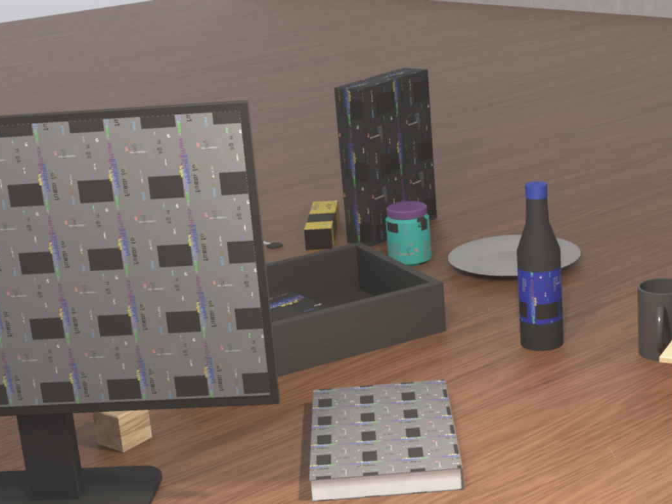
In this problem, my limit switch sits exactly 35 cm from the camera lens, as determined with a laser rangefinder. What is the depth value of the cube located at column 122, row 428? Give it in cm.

159

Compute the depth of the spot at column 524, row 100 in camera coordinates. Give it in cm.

345

